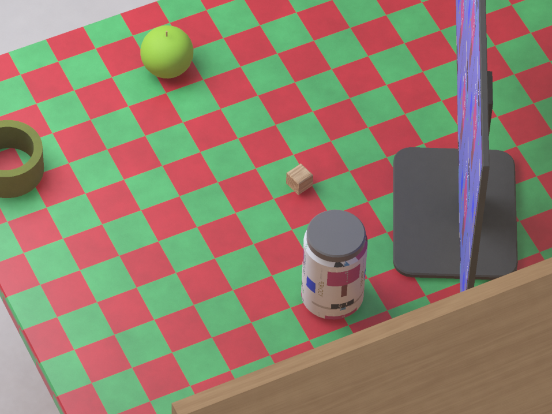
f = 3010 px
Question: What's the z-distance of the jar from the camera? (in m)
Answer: 3.95 m

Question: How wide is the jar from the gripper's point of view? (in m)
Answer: 0.08 m

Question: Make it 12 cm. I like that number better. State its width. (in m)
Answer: 0.08 m

